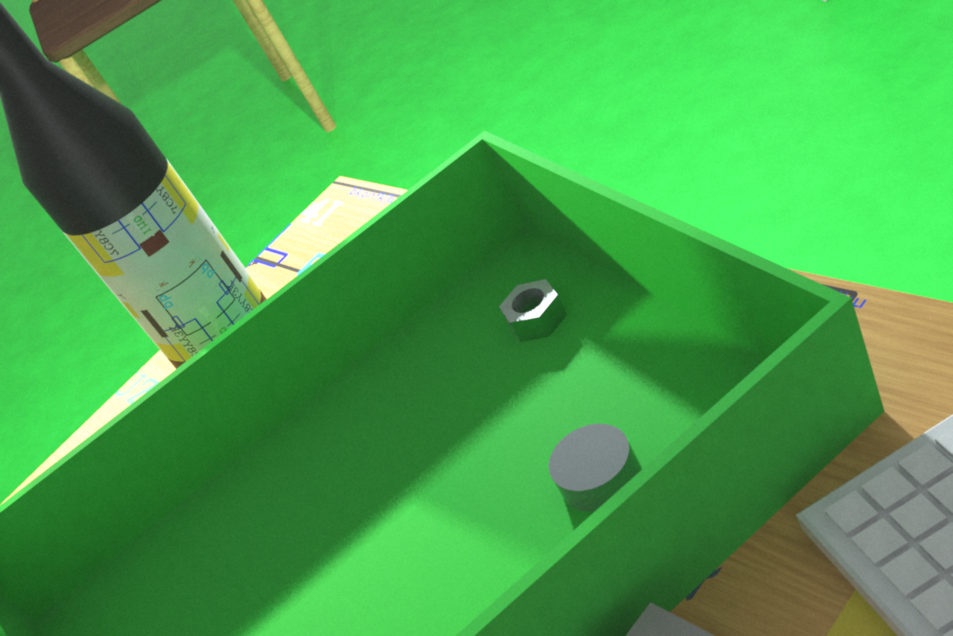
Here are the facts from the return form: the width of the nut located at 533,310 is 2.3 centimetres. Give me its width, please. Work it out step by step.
Physical size: about 2.3 cm (from the question)
No estimate is needed, so the answer is 2.3 cm.
